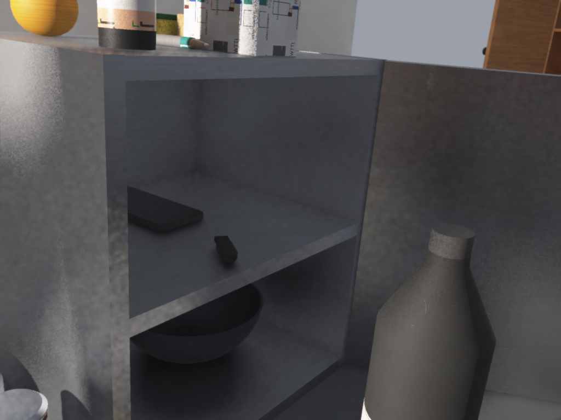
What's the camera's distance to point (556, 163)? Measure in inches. 24.2 inches
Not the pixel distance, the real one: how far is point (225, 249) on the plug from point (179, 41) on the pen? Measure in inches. 8 inches
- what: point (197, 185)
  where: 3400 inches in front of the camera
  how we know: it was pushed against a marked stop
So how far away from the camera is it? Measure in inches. 3400 inches can't be right. It looks like about 30.6 inches.
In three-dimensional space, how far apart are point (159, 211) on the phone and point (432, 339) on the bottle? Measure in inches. 14.7 inches
